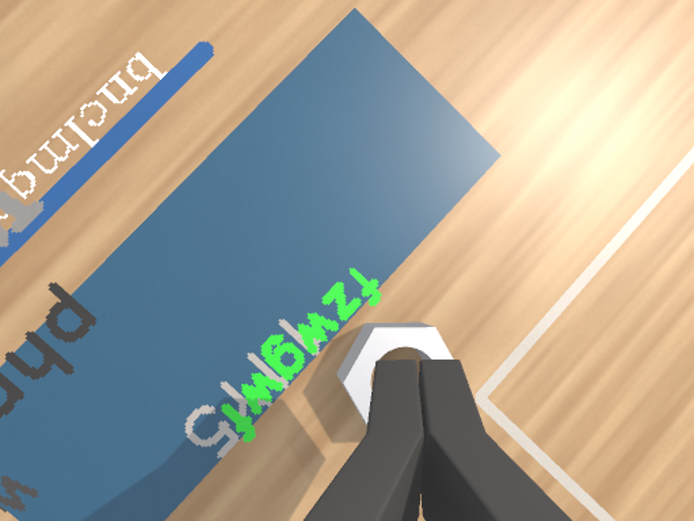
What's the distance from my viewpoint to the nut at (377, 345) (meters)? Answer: 0.154 metres
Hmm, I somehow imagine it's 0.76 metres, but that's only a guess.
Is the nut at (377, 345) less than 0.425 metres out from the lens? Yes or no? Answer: yes
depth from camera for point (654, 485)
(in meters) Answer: 0.179 metres
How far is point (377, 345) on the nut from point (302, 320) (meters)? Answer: 0.022 metres
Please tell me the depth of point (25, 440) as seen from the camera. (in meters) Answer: 0.156 metres
